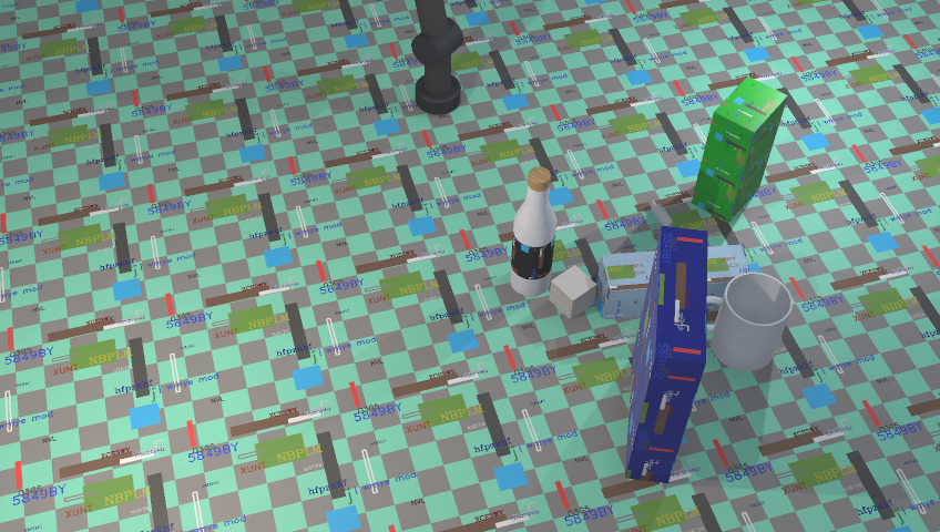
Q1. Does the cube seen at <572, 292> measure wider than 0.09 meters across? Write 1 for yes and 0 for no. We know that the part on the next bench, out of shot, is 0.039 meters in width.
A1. 0

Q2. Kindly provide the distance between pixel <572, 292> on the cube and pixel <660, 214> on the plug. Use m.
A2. 0.23 meters

